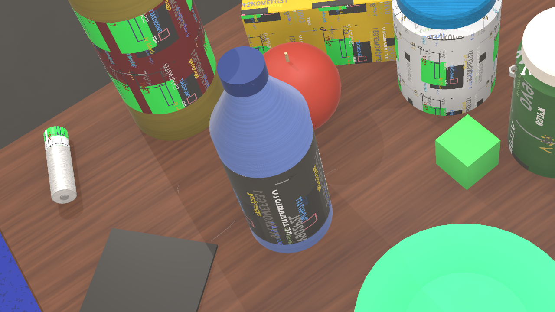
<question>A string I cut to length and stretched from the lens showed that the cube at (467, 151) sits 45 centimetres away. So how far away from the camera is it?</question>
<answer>45 centimetres</answer>
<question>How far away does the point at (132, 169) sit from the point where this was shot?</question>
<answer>roughly 51.4 centimetres</answer>
